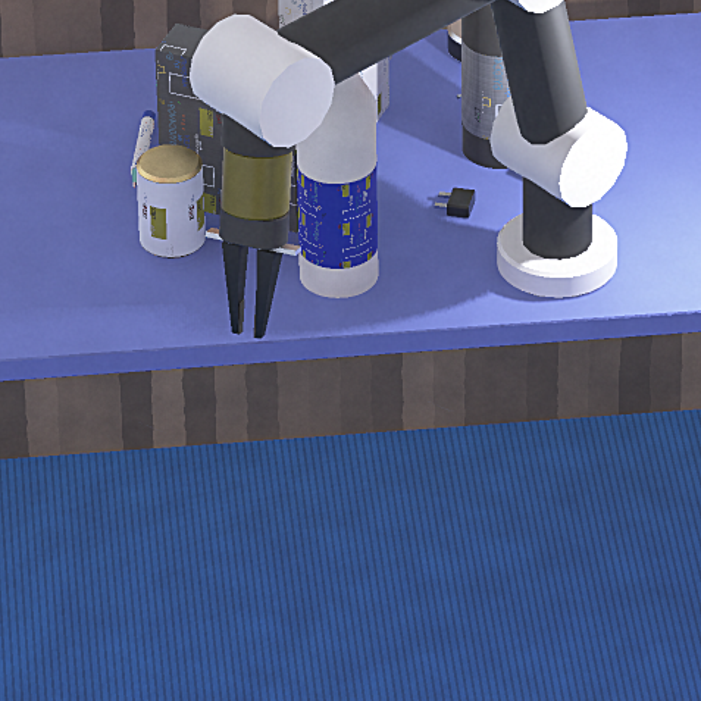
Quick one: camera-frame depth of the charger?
approx. 5.61 metres
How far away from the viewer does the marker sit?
approx. 5.72 metres
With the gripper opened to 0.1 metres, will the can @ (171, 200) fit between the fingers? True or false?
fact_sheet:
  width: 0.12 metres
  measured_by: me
false
